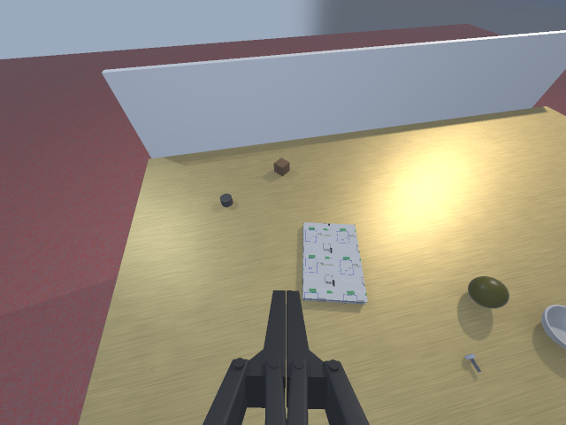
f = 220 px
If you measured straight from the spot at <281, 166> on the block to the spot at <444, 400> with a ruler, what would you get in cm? 57
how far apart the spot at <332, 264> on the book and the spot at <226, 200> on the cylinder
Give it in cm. 30.5
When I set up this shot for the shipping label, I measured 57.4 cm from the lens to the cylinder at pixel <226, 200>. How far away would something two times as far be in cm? 114.8
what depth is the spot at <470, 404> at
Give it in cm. 33.8
